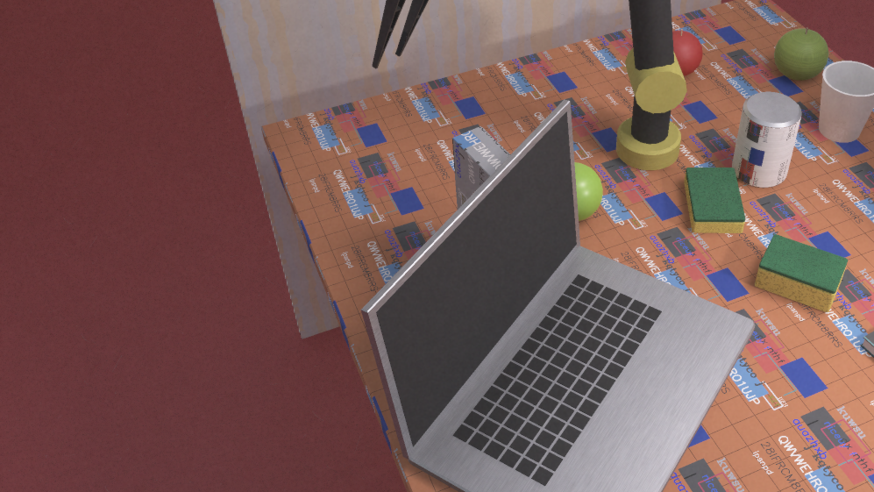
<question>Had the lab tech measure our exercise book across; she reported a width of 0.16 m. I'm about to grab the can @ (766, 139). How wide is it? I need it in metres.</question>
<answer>0.071 m</answer>
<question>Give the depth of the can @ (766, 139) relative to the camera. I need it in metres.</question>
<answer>1.223 m</answer>
